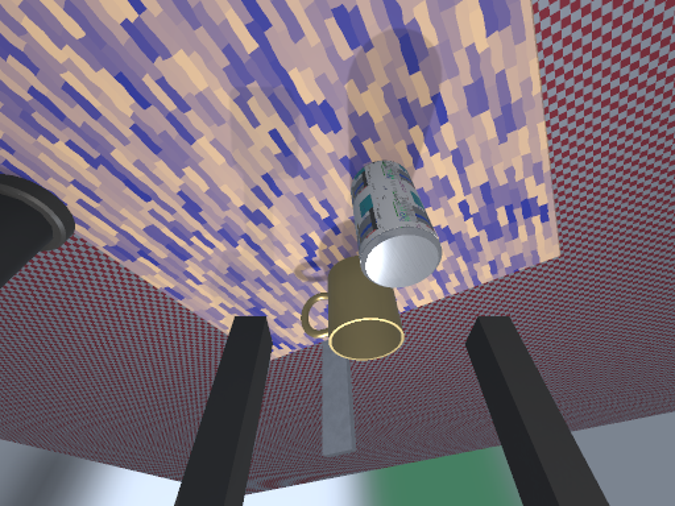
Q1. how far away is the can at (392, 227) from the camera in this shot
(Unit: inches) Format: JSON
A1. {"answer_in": 8.9}

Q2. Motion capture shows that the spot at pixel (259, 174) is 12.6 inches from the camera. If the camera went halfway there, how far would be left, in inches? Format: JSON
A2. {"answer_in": 6.3}

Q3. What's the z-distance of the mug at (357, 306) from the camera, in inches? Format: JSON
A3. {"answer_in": 13.4}

